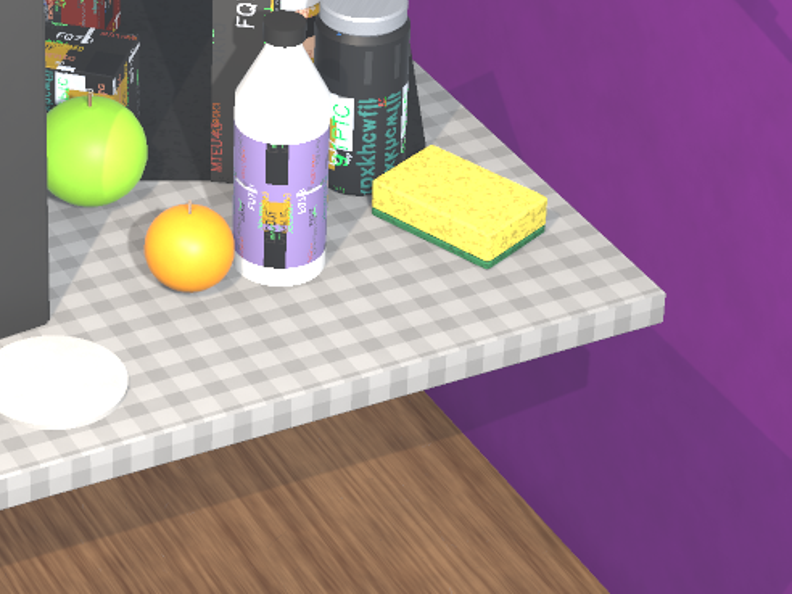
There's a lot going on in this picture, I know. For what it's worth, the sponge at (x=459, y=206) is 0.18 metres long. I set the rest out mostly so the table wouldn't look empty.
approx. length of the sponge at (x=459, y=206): 0.18 metres
